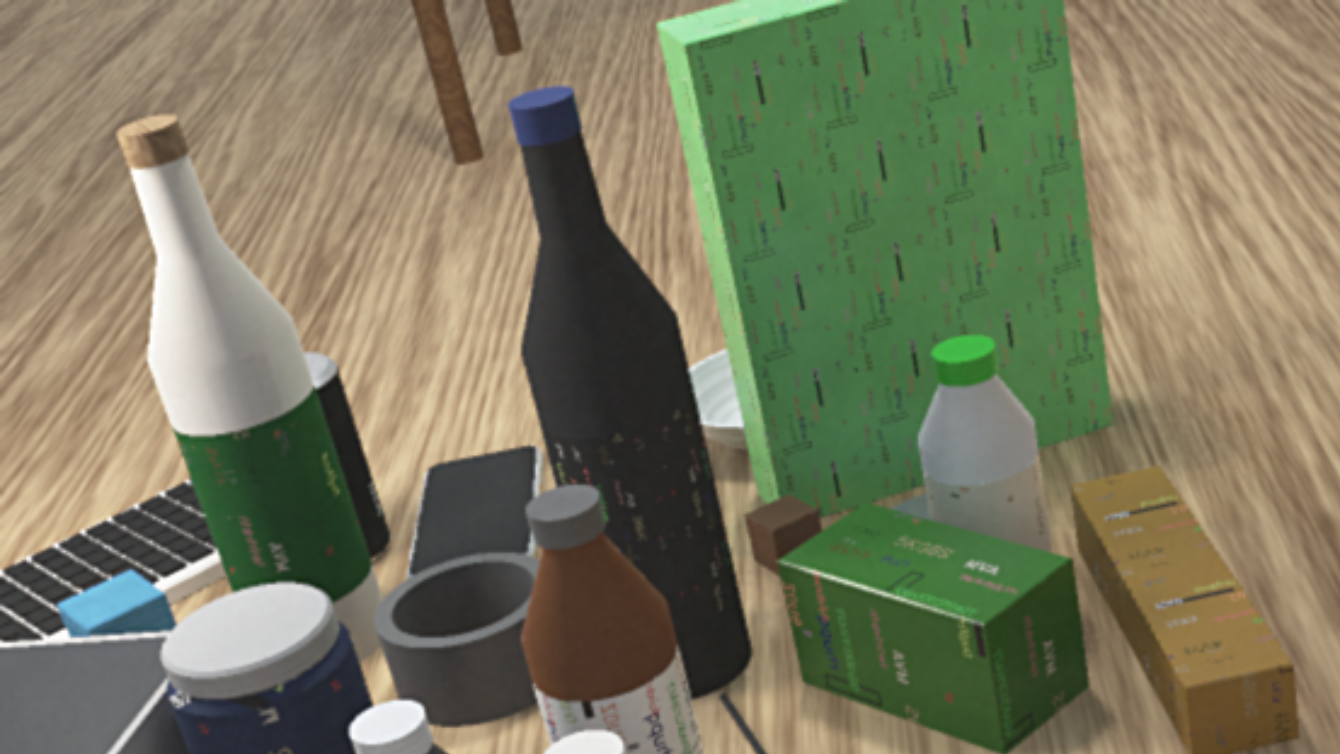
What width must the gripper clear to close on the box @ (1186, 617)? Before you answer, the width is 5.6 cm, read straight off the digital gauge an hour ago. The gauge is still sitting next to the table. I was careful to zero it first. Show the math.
Actual size = 5.6 cm (as stated)
So the width is 5.6 cm.
